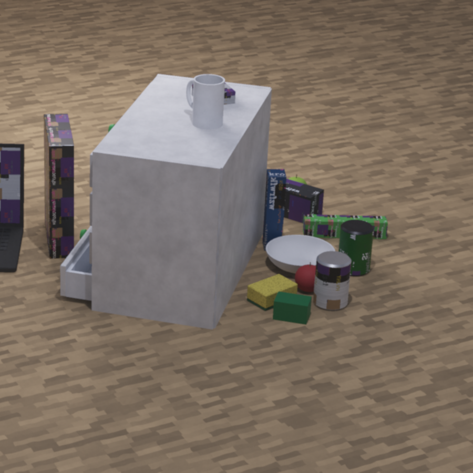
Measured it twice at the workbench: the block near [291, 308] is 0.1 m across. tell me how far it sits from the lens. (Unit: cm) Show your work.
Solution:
True span = 10.0 cm (from the question)
Endpoints: (273, 305), (310, 310)
Span in pixels = √((310 - 273)² + (310 - 305)²) = 37 px
Focal length ≈ 1490 px
Distance = focal length × true span / span in pixels = 1490 × 10.0 / 37 = 402.7 cm
